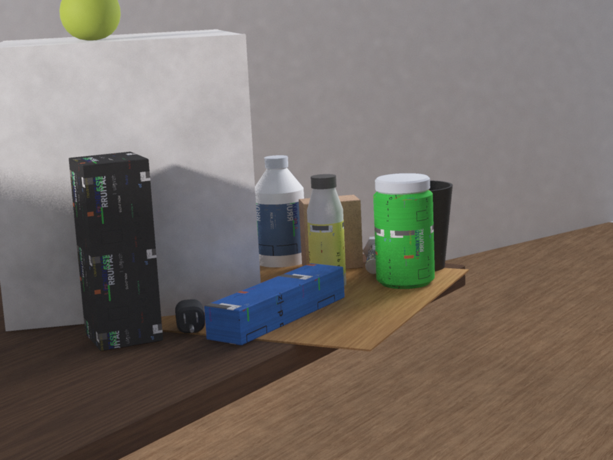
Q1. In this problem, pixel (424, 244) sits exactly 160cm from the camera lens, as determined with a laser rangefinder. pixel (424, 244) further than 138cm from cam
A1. Yes.

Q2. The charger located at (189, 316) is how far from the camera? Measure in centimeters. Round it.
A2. The camera is 144cm from the charger located at (189, 316).

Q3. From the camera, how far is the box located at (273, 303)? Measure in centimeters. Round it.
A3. The depth is 144cm.

